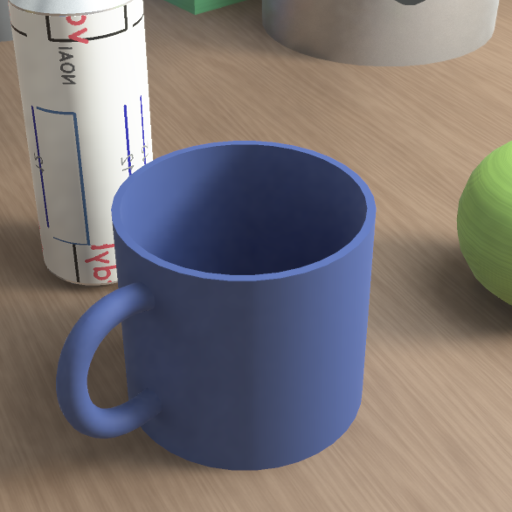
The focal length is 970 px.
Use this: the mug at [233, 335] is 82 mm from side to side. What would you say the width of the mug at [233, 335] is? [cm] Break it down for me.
True size ≈ 8.2 cm (from the question)
No estimate is needed, so the answer is 8.2 cm.
